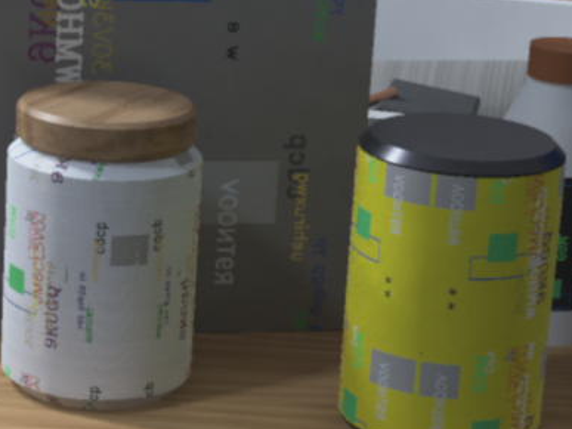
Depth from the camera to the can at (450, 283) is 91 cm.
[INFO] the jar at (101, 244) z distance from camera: 93.3 cm
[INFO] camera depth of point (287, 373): 101.6 cm
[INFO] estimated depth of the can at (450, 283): 91 cm
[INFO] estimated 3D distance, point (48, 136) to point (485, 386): 20.1 cm
